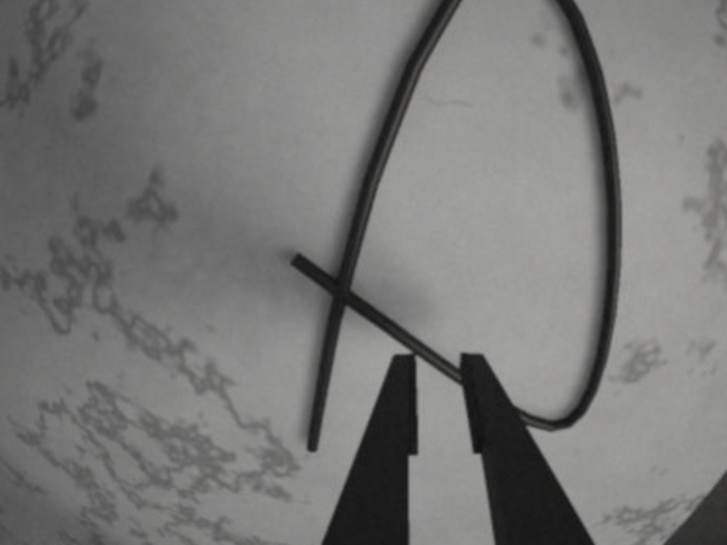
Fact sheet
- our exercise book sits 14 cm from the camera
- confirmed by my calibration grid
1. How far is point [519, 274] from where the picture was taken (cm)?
13.9 cm
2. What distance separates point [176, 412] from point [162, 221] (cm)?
9.8 cm
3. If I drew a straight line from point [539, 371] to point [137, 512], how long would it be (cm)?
28.6 cm
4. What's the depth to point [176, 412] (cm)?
18.5 cm
